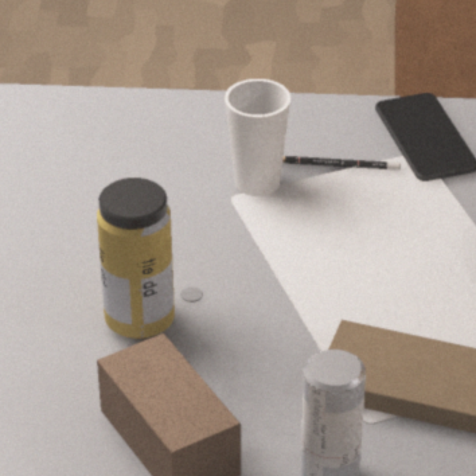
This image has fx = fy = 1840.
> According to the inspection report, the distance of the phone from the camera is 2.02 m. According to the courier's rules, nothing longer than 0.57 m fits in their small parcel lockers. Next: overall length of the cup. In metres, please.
around 0.12 m
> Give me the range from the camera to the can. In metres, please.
around 1.58 m
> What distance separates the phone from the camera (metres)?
2.02 m
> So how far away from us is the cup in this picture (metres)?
around 1.89 m
